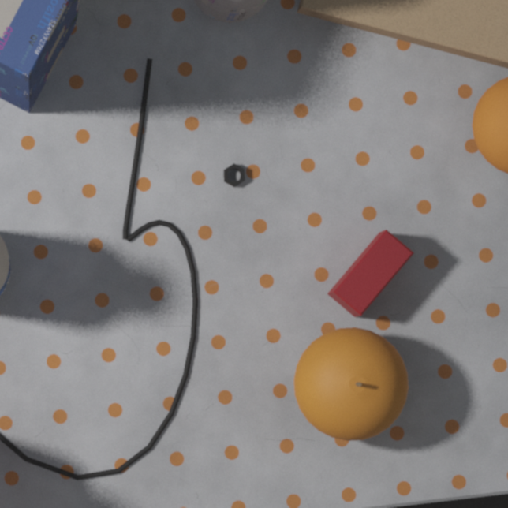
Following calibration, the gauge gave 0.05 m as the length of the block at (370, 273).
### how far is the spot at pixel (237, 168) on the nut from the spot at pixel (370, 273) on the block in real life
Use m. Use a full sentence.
A straight line from the spot at pixel (370, 273) on the block to the spot at pixel (237, 168) on the nut would be 0.1 m long.

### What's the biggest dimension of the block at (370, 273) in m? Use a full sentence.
The span of the block at (370, 273) along its longest direction is 0.05 m.

